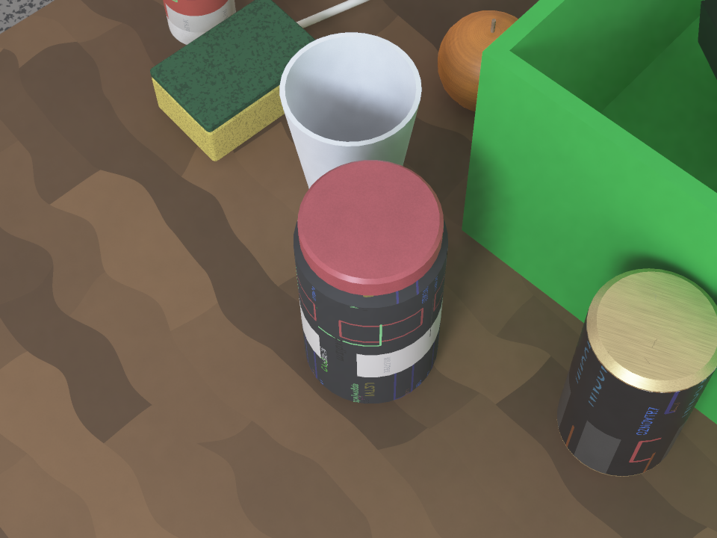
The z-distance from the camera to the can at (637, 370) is 23.2 inches.
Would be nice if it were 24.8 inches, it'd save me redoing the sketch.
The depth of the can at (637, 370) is 23.2 inches.
